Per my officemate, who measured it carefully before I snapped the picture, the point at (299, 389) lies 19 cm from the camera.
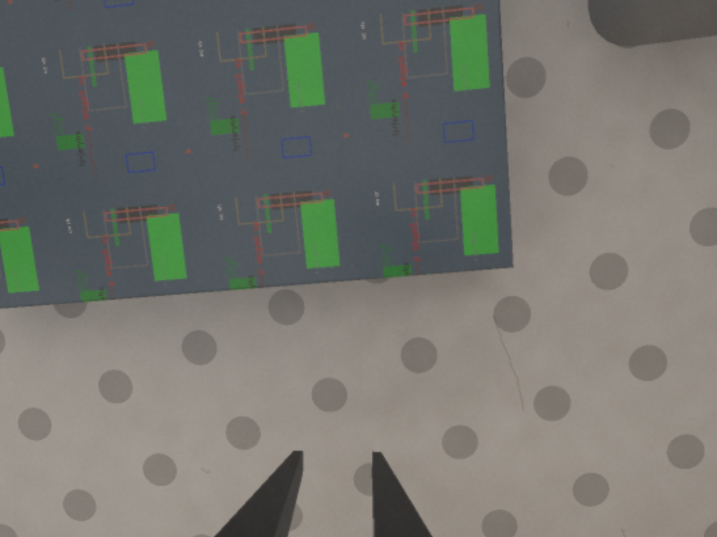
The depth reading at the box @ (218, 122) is 15 cm.
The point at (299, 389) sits 19 cm from the camera.
